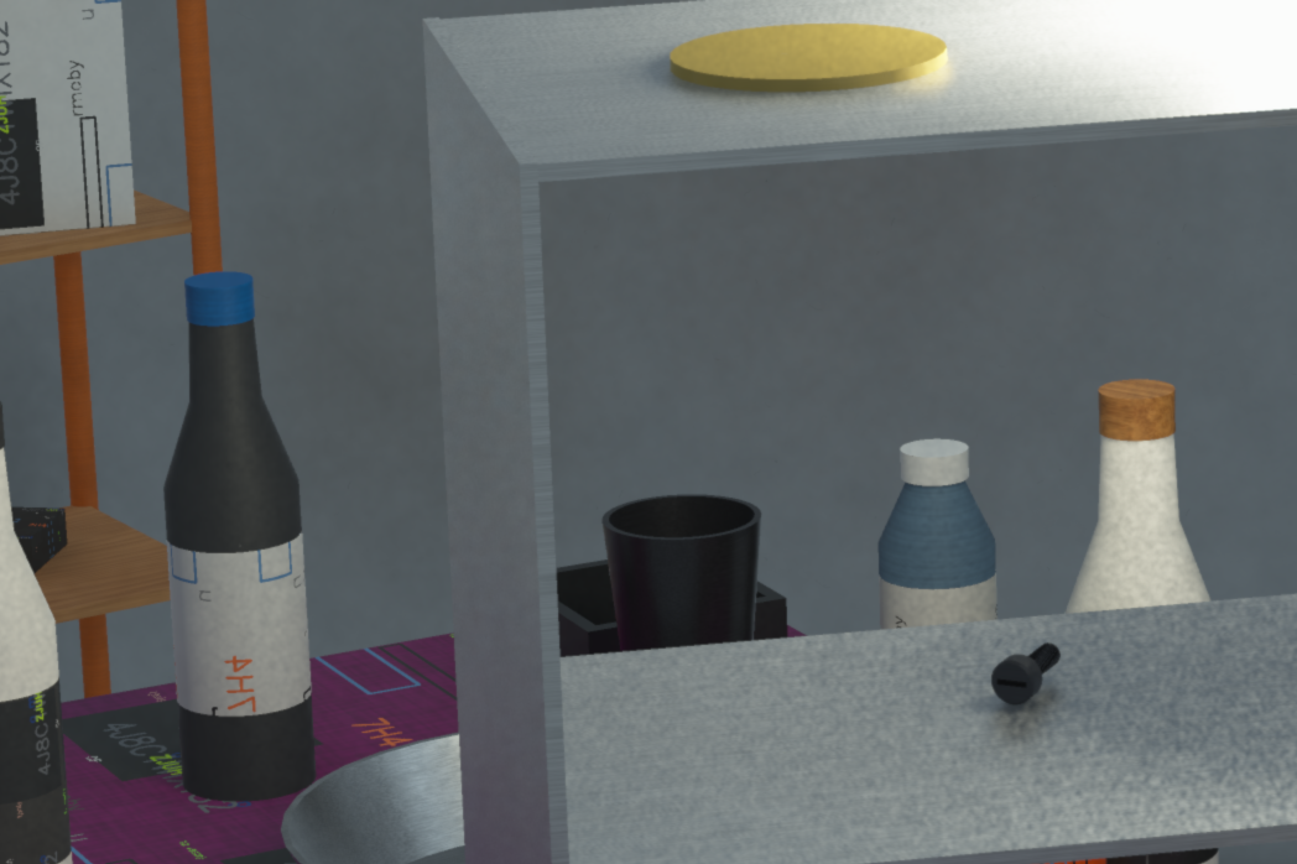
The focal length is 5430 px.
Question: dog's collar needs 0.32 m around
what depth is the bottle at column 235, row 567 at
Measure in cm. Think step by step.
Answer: Real size ≈ 5.9 cm
Edge pixels: (167, 540), (301, 532)
Size in the image = √((301 - 167)² + (540 - 532)²) = 134 px
Depth = focal length × real size / size in the image = 5430 × 5.9 / 134 = 239.1 cm
